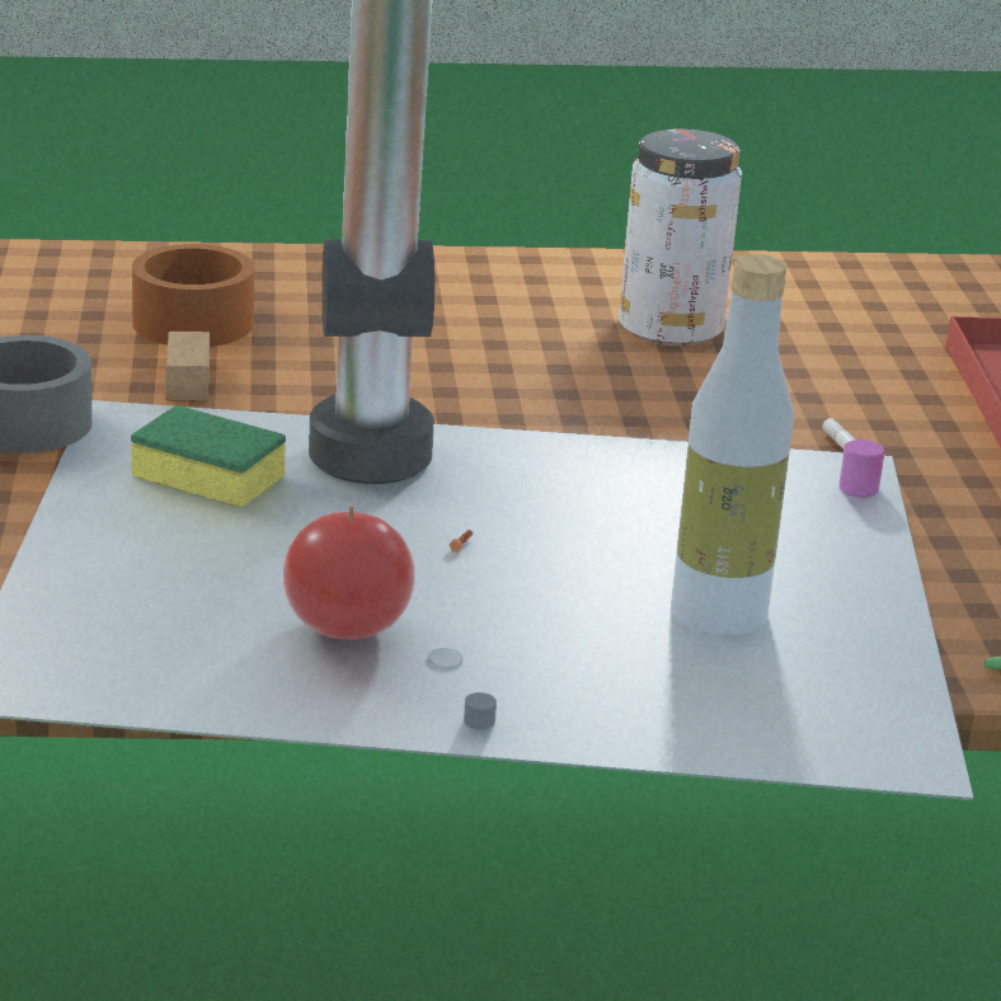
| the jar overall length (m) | 0.17 |
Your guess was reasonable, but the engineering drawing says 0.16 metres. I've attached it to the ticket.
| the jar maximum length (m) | 0.16 |
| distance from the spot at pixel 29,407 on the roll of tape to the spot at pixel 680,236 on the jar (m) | 0.5 |
